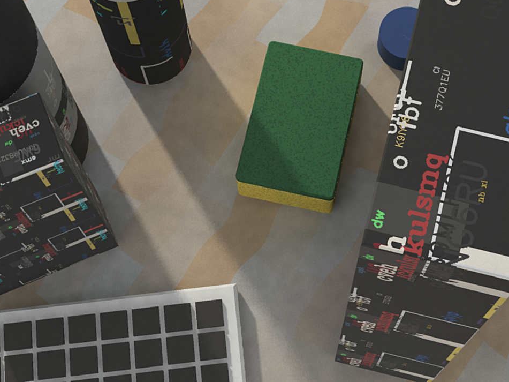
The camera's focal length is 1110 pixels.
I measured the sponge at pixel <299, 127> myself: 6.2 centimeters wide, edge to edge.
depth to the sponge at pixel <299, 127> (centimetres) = 68.7
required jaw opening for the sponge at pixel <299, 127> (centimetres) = 6.2
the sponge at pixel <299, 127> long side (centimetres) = 10
